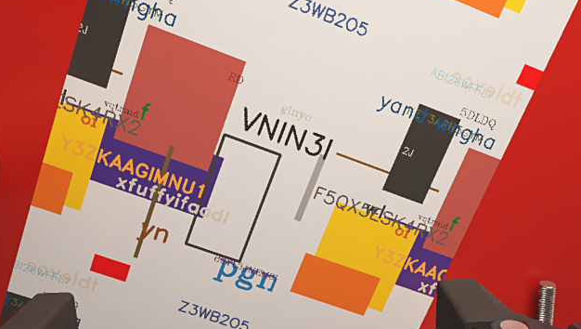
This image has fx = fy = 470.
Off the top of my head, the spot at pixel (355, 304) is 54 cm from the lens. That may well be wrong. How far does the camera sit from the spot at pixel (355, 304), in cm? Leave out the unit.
25.2
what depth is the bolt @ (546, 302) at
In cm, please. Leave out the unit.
24.4
